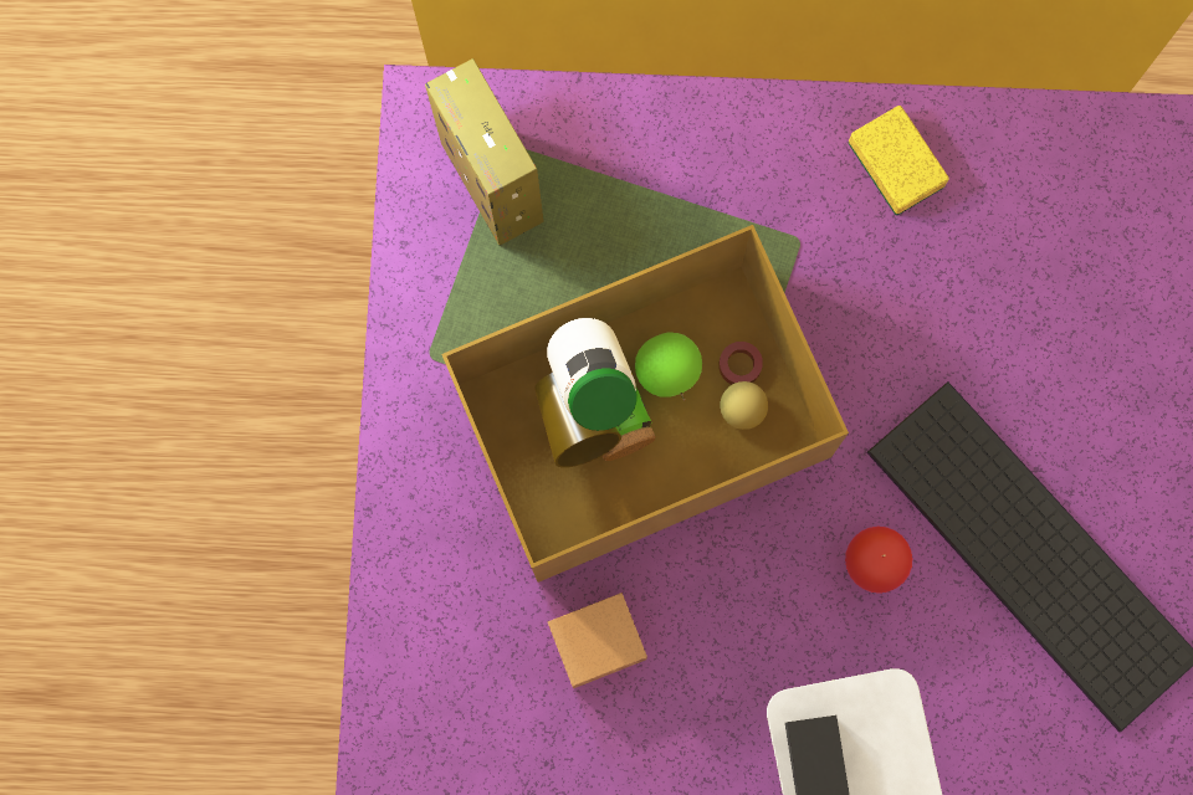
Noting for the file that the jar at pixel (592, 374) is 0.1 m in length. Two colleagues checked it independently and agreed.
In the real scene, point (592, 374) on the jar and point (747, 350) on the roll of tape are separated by 0.22 m, point to point.
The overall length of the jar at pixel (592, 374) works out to 0.1 m.
